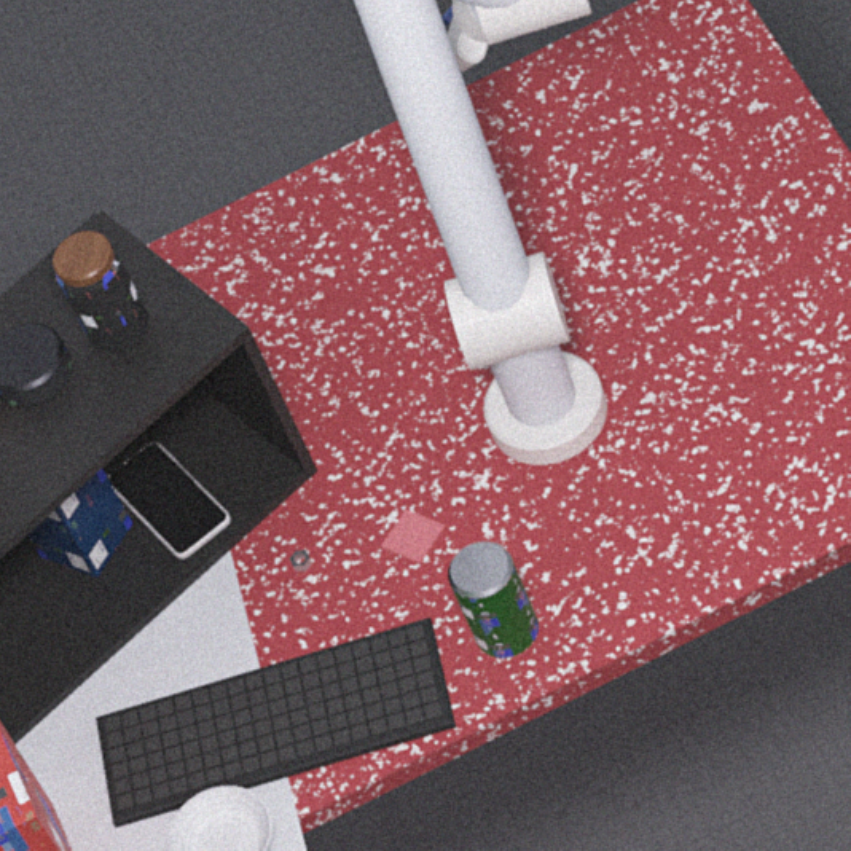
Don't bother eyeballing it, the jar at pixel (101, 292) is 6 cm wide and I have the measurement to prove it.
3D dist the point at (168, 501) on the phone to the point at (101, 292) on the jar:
33 cm
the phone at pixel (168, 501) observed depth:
430 cm
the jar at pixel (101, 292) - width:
6 cm
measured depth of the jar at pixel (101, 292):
405 cm
